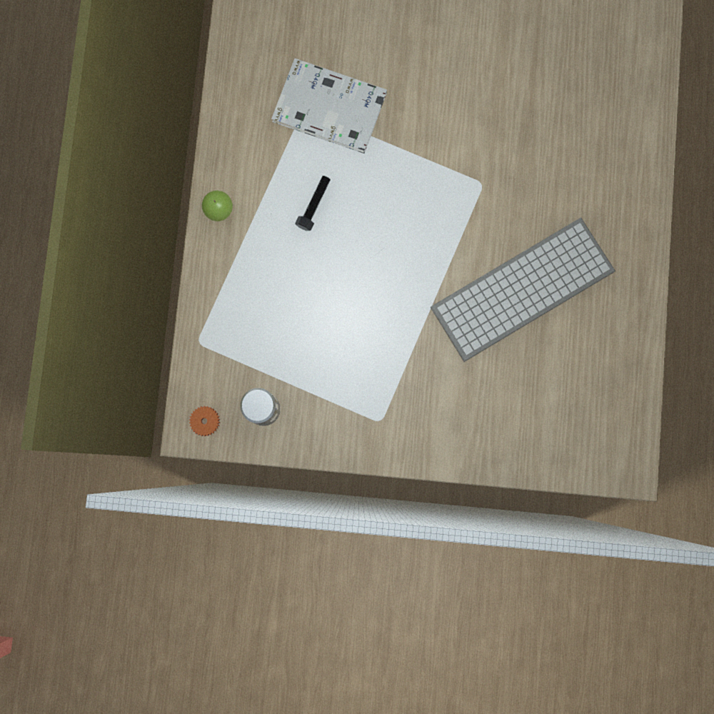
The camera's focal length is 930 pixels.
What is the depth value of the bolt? About 6.2 ft.
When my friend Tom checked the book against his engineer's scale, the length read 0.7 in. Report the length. Roughly 0.7 ft. The 0.7 in figure must have the wrong number or unit.
